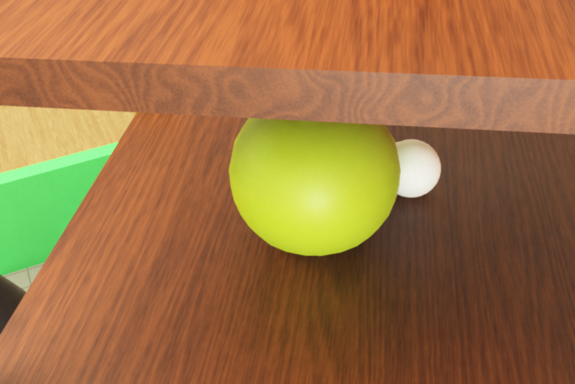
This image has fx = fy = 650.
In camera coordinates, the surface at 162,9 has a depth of 6.5 inches.
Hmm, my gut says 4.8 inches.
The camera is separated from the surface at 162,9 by 6.5 inches.
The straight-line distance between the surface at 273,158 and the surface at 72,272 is 4.4 inches.
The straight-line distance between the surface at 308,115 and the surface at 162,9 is 2 inches.
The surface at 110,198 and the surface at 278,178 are 4.7 inches apart.
